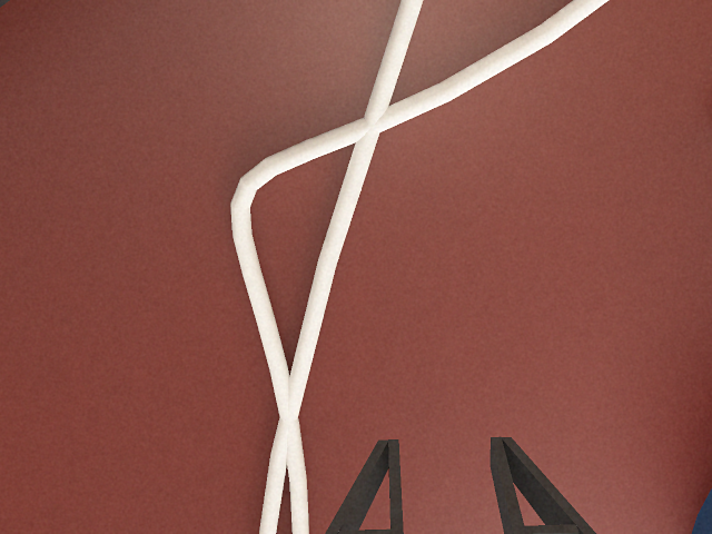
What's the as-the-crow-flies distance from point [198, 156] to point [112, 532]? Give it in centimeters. 11
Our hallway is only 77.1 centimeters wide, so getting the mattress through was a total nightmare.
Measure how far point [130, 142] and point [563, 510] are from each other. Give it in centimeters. 12.8
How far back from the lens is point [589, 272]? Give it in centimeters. 20.8
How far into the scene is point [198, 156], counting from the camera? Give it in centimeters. 20
